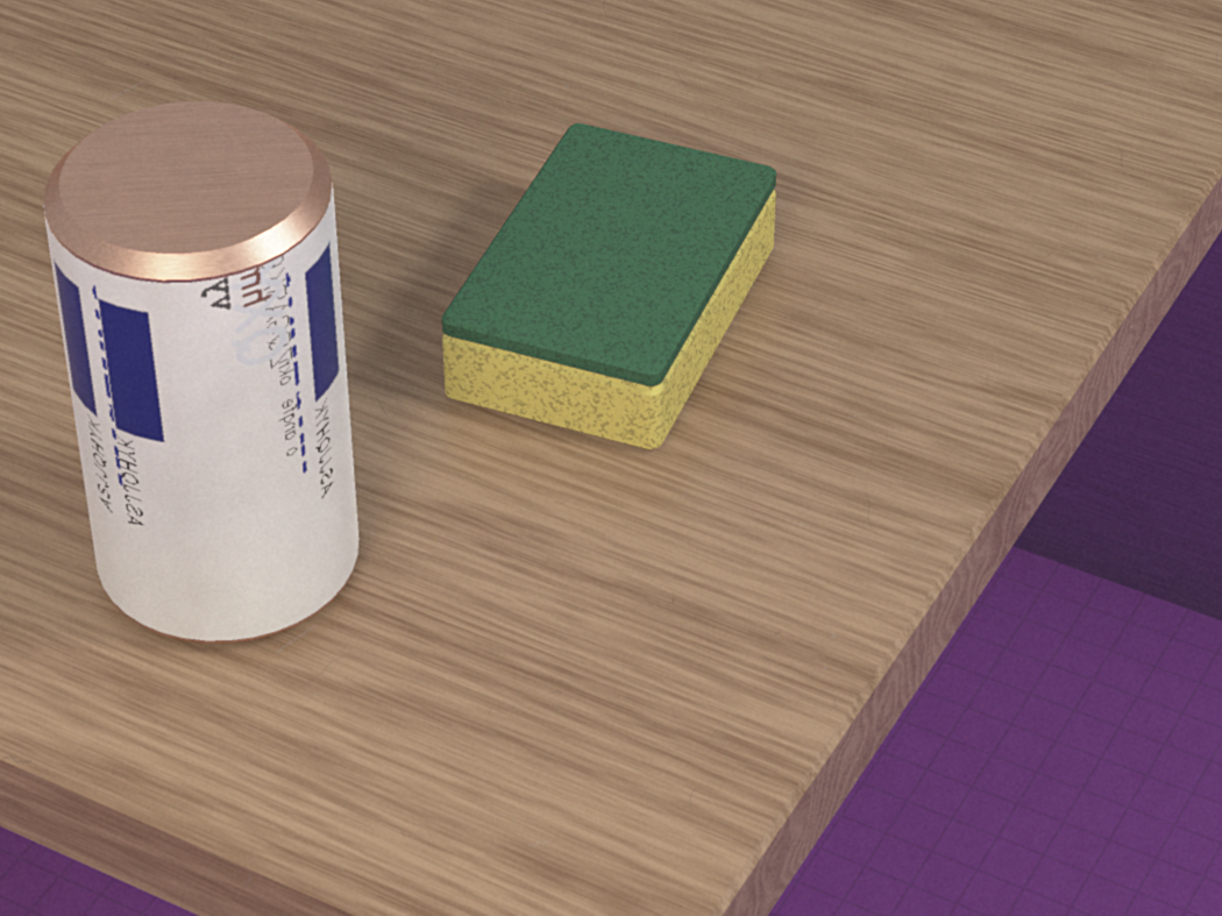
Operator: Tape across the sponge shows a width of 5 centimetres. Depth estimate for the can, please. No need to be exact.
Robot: Around 55 centimetres.
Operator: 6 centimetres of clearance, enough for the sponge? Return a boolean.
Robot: True
